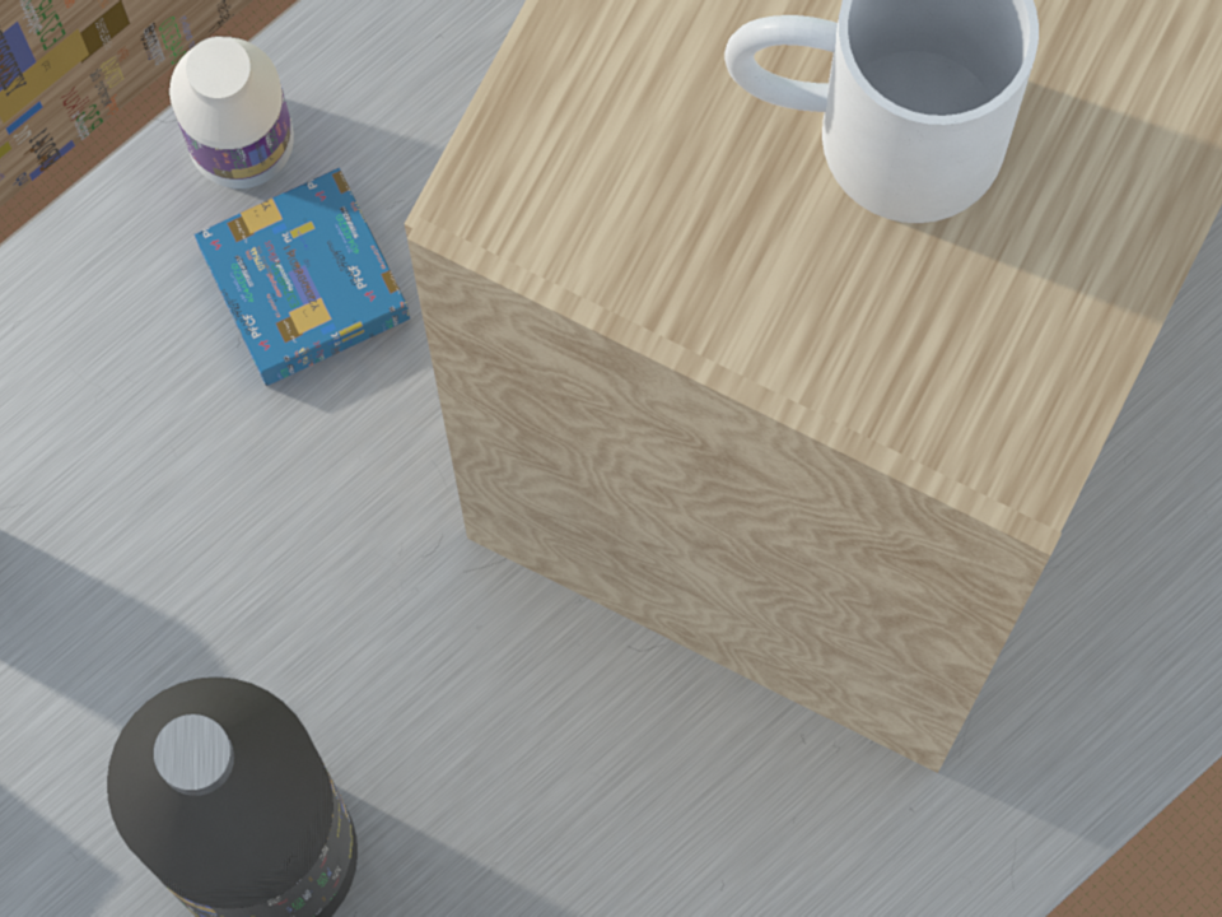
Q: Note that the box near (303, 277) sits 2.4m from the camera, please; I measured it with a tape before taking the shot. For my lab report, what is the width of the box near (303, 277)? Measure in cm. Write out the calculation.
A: Distance from the camera ≈ 240.0 cm (as stated)
Opposite edges: (230, 310), (375, 242)
Apparent size = √((375 - 230)² + (310 - 242)²) = 160 px
Focal length ≈ 3860 px
True size = distance from the camera · apparent size / focal length = 240.0 · 160 / 3860 = 9.9 cm
